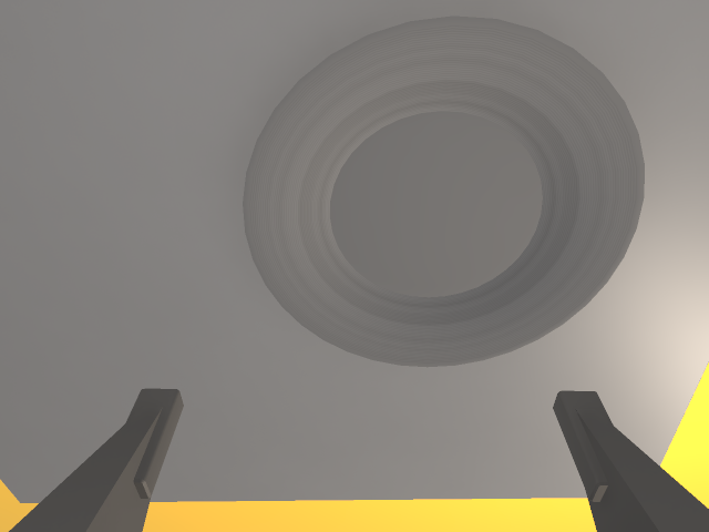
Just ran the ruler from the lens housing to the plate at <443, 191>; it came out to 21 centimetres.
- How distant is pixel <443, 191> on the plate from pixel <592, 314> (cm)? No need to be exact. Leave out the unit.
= 11
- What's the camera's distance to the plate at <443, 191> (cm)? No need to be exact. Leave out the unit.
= 21
